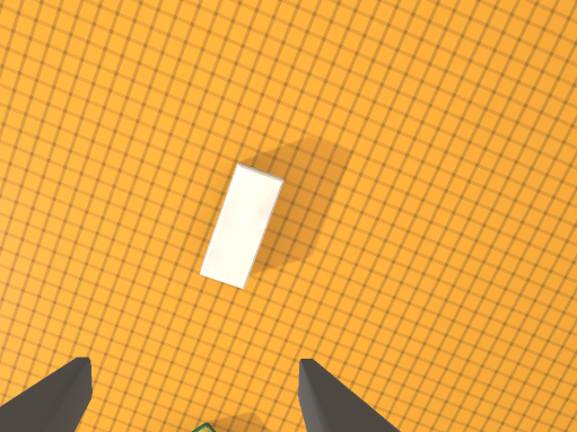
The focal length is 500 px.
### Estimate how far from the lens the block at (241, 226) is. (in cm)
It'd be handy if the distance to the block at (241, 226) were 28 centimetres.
35 centimetres.

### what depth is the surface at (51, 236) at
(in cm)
36.9 centimetres.

